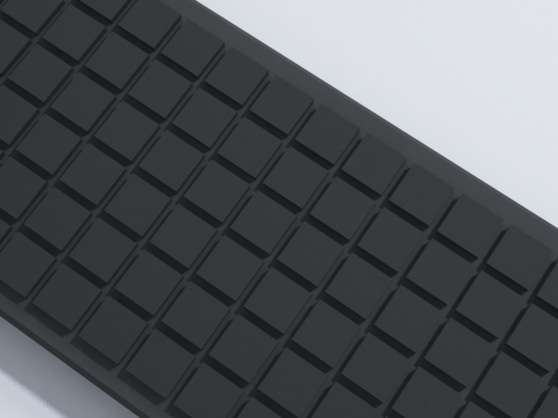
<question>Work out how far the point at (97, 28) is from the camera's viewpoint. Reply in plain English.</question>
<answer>34.6 cm, roughly.</answer>
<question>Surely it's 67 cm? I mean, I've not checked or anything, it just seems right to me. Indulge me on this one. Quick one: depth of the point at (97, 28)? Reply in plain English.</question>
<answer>It's about 34.6 cm away.</answer>
